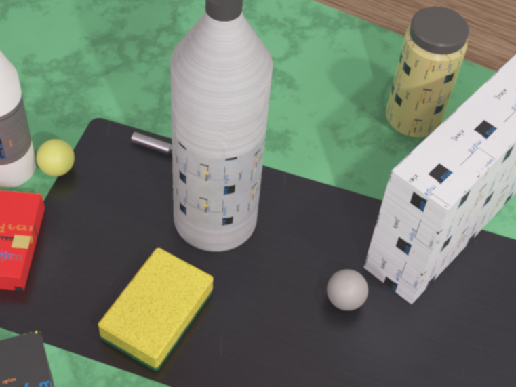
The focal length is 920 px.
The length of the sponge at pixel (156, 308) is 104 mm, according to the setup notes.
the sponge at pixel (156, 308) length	104 mm
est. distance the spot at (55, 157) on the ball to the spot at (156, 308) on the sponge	208 mm
